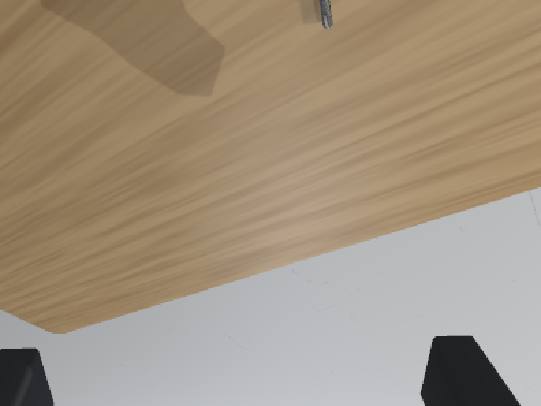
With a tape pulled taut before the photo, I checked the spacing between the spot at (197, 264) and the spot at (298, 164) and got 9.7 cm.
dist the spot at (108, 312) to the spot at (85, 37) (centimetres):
21.3
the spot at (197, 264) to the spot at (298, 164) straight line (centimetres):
9.7
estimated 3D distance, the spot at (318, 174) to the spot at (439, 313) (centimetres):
13.8
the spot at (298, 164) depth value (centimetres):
22
